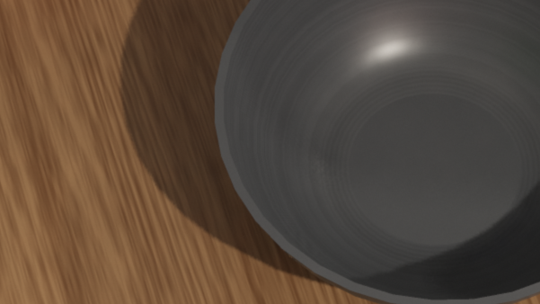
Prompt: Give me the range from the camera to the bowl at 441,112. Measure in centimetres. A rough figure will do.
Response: Roughly 66 cm.

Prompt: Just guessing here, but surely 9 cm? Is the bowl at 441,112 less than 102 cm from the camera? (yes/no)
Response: Yes.

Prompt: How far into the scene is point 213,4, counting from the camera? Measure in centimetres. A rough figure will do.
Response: Roughly 69 cm.

